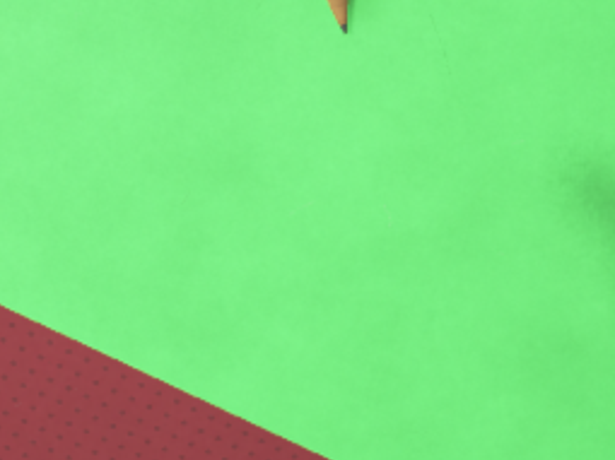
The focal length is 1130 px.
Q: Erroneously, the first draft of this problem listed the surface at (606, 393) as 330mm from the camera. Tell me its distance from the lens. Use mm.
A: Depth: 413mm.
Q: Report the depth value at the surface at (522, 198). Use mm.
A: I'd say 372mm.
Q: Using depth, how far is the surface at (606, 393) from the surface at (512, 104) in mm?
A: About 123mm.
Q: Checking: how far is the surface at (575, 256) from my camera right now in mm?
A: It's about 384mm away.
